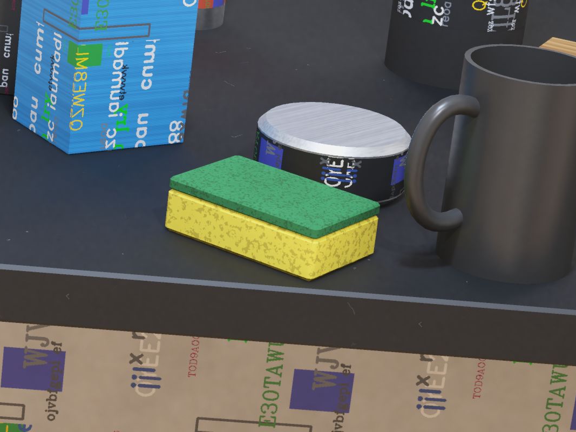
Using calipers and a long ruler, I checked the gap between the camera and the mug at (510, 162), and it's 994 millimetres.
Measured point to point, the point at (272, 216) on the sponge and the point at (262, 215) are 5 millimetres apart.
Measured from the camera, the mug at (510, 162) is 994 millimetres away.
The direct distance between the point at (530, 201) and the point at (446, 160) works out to 170 millimetres.
